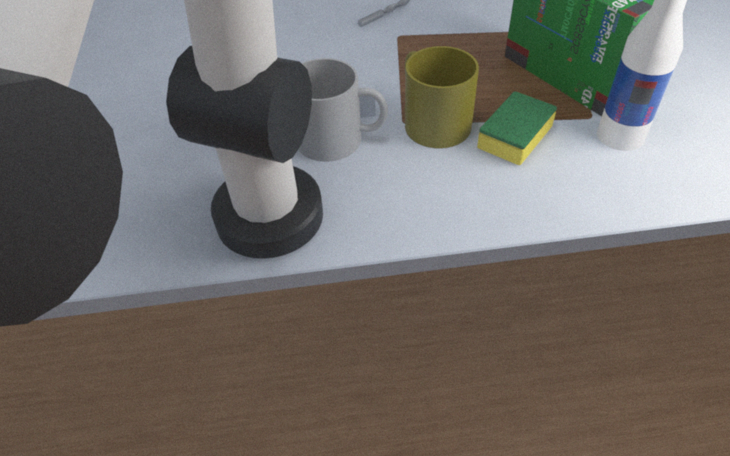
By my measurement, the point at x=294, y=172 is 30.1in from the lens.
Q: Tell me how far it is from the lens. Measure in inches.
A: 30.1
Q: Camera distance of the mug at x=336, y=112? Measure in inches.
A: 30.4
